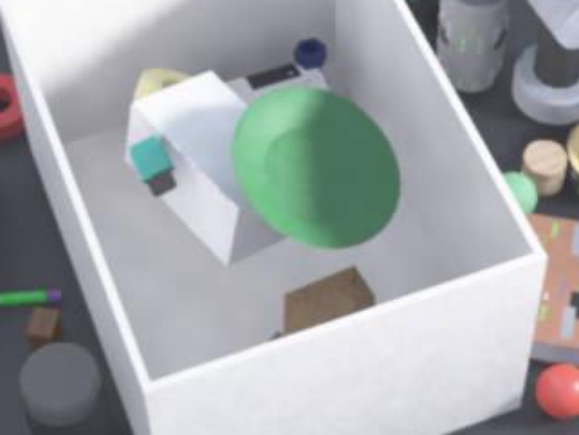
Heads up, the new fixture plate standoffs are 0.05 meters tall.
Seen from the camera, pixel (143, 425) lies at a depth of 1.25 meters.
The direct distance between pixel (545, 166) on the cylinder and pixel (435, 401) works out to 0.27 meters.
